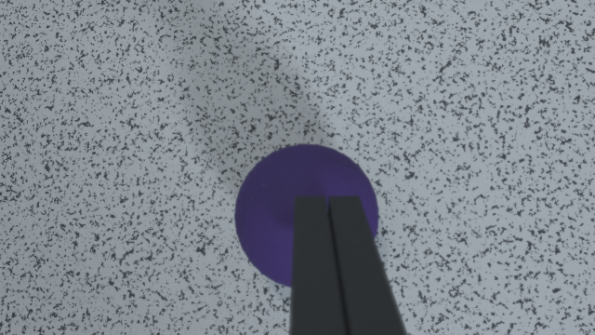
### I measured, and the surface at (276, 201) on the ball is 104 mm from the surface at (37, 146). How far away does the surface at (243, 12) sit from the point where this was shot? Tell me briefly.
169 mm.

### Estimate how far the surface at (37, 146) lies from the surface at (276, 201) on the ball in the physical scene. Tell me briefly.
I'll go with the given 104 mm.

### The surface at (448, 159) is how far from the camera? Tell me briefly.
151 mm from the camera.

